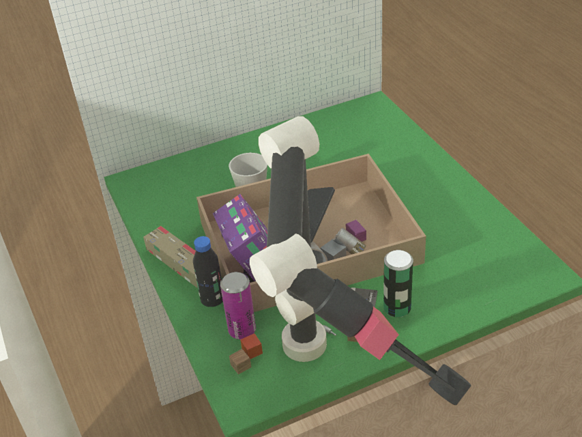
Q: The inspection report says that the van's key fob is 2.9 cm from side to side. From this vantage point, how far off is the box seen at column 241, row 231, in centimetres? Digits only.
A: 157.2
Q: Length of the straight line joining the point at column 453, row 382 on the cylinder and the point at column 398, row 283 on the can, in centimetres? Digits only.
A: 39.5
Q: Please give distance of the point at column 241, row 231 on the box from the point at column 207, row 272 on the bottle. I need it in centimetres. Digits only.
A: 10.3
